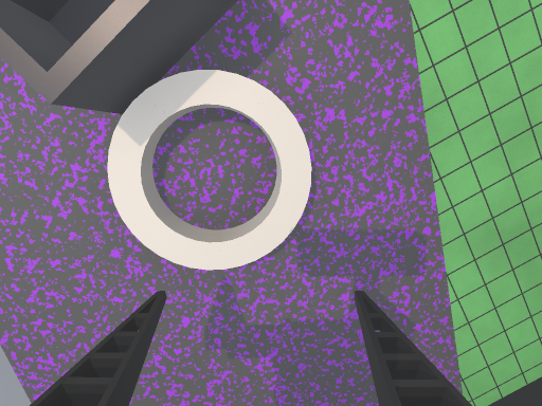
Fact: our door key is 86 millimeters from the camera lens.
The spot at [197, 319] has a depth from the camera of 220 millimeters.
